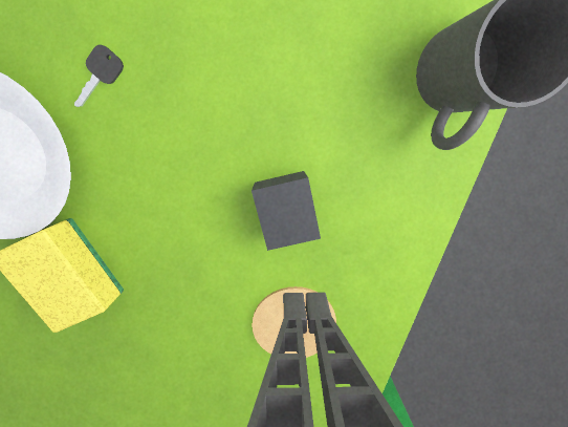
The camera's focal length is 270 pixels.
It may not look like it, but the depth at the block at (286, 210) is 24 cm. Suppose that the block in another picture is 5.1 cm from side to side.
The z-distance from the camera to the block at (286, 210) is 24 cm.
